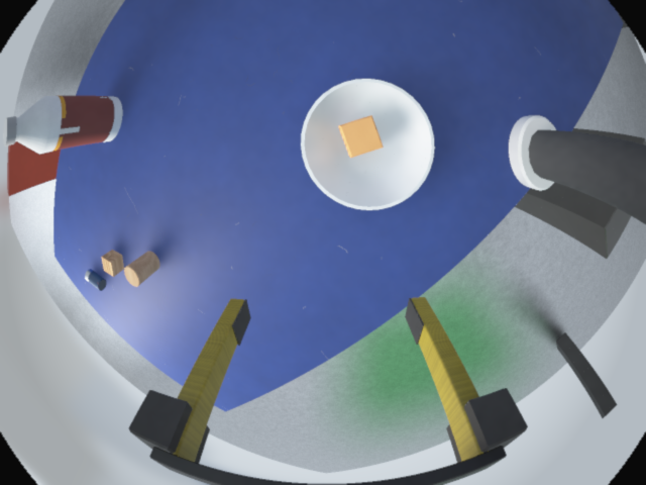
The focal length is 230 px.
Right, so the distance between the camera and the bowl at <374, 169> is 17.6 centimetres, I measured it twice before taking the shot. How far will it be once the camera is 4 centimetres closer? 13.6 centimetres
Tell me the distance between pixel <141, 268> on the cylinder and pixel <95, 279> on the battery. 17.3 centimetres
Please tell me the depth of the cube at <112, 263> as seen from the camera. 21.6 centimetres
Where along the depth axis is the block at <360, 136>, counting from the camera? 14.5 centimetres
